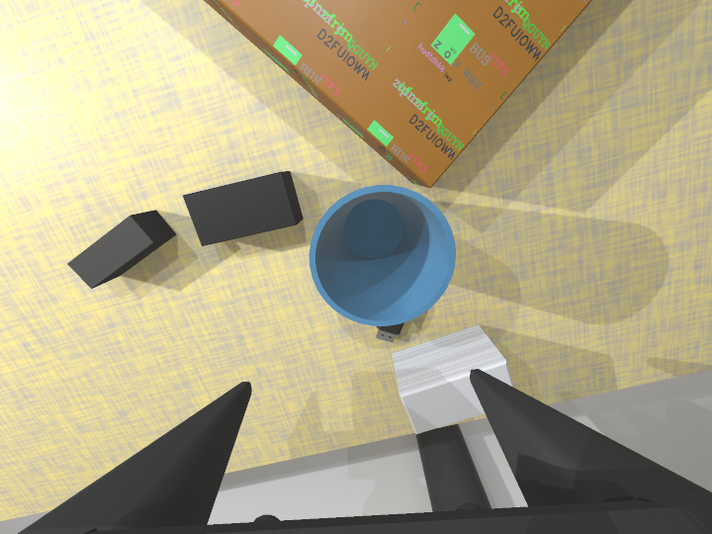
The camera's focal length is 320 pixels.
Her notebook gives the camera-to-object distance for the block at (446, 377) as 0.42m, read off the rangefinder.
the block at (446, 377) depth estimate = 0.42m
